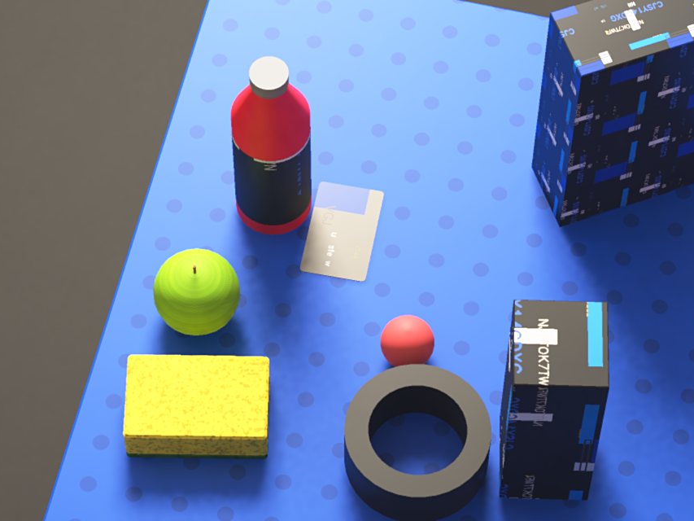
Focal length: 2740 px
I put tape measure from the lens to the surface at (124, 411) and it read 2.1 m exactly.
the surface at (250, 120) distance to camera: 2.1 m
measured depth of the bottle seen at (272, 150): 2.1 m
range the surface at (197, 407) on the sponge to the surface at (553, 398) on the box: 0.3 m
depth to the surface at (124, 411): 2.1 m
